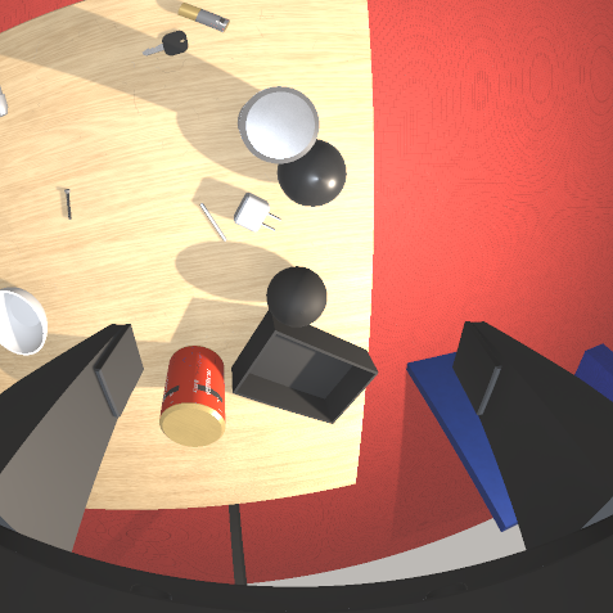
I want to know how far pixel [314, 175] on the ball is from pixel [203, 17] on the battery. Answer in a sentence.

Taking depth into account, pixel [314, 175] on the ball and pixel [203, 17] on the battery are 7.5 inches apart.

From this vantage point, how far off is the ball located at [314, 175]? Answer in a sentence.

Seen from the camera, the ball located at [314, 175] lies at a depth of 11.7 inches.

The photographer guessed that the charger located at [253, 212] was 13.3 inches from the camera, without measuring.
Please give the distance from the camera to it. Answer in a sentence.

Measured from the camera, the charger located at [253, 212] is 13.5 inches away.

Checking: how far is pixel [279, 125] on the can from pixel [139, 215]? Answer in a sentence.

A string stretched from pixel [279, 125] on the can to pixel [139, 215] would measure 8.3 inches.

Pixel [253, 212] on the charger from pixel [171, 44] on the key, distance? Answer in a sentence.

A string stretched from pixel [253, 212] on the charger to pixel [171, 44] on the key would measure 7.6 inches.

